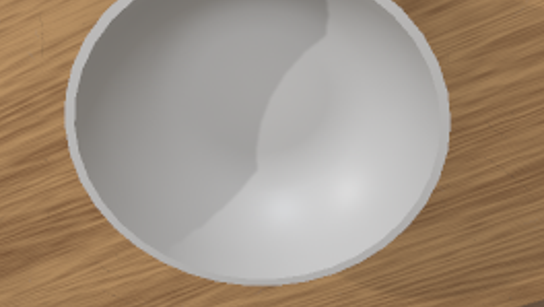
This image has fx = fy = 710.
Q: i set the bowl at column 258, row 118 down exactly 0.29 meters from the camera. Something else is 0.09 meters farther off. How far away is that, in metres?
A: 0.38 meters
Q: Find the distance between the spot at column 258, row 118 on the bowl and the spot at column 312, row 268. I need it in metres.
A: approx. 0.064 meters
